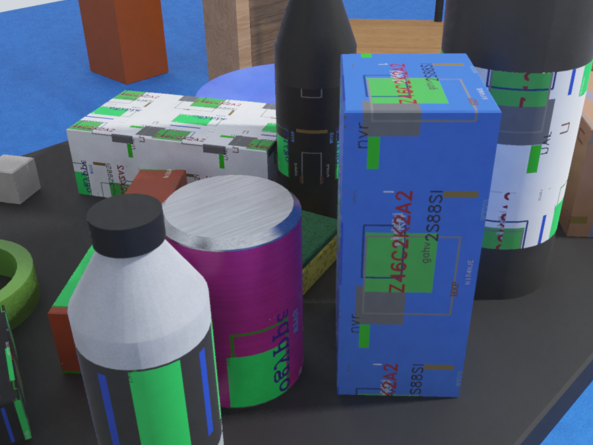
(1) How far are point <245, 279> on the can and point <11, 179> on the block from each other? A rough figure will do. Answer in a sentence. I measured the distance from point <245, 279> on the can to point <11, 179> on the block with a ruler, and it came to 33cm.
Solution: Point <245, 279> on the can and point <11, 179> on the block are 33cm apart.
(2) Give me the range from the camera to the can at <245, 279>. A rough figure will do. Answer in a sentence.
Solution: The camera sees the can at <245, 279> at a depth of 32cm.
